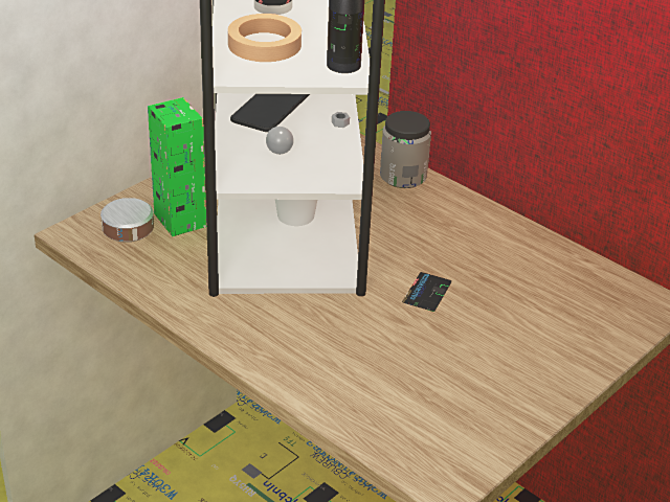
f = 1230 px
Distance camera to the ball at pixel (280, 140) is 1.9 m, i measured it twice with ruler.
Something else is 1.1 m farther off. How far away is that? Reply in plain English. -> Going by the figure you gave, it's 3 m.
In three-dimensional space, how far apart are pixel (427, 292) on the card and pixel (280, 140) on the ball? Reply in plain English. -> I get 0.34 m.
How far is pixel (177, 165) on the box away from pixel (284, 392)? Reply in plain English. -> 0.44 m
